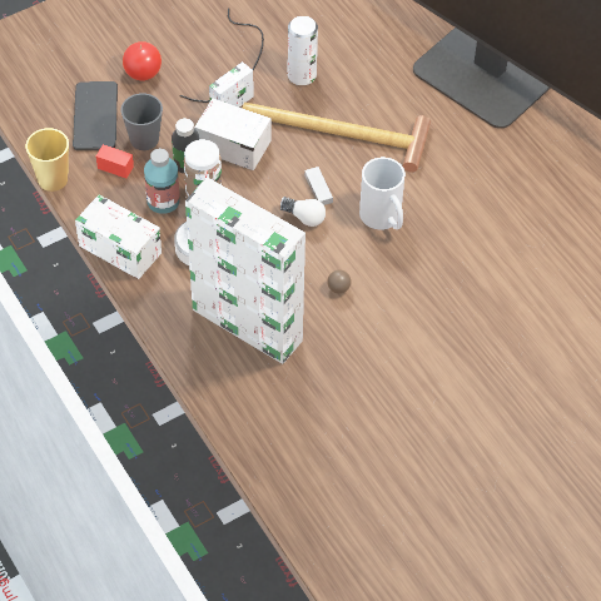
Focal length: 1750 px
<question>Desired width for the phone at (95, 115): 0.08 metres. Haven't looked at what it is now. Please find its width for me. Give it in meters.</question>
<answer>0.07</answer>
